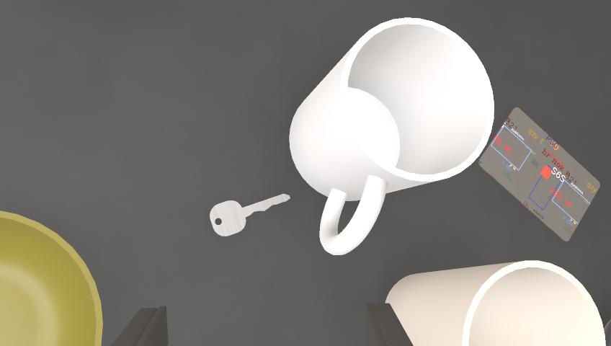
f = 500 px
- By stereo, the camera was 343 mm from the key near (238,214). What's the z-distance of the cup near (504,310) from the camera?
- 325 mm.
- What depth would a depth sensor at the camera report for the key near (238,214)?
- 343 mm.
